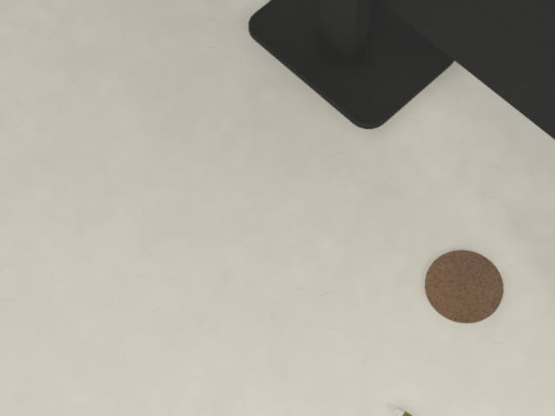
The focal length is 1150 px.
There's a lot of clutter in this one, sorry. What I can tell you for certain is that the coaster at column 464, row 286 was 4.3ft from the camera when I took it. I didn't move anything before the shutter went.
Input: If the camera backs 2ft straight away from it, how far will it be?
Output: 6.3ft
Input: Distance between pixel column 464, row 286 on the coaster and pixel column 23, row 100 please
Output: 1.9ft
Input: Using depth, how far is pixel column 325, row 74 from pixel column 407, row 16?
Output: 0.5ft
